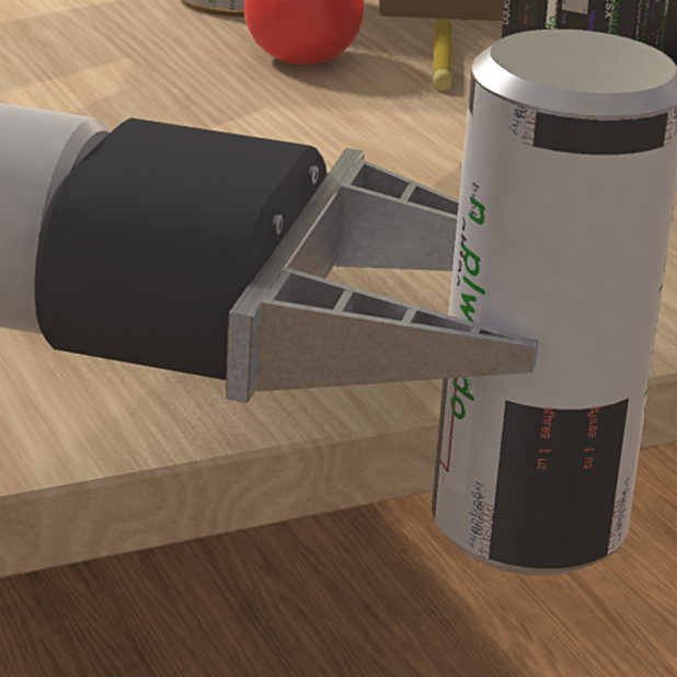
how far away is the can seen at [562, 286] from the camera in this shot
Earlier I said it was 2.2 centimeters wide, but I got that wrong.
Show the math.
True size ~ 5.1 cm
Edge pixels: (452, 291), (658, 314)
Size in the image = sqrt((658 - 452)**2 + (314 - 291)**2) = 207 px
Focal length ~ 2020 px
Distance = focal length * true size / size in the image = 2020 * 5.1 / 207 = 49.8 cm
